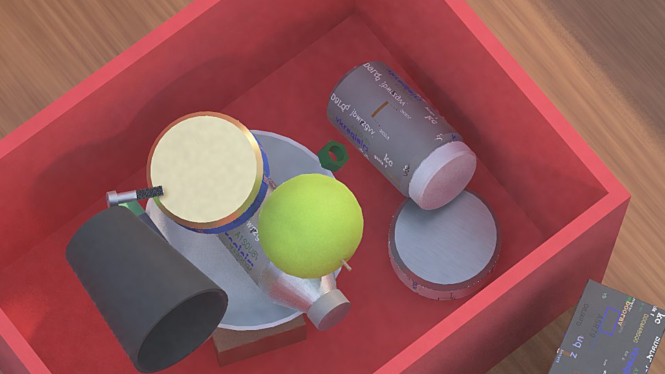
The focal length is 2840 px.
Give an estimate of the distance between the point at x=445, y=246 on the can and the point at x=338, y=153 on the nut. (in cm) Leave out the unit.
11
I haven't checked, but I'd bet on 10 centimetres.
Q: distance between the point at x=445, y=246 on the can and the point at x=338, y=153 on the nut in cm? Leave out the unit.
11
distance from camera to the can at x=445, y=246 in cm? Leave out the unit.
213
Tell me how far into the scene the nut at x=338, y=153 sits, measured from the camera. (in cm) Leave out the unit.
210
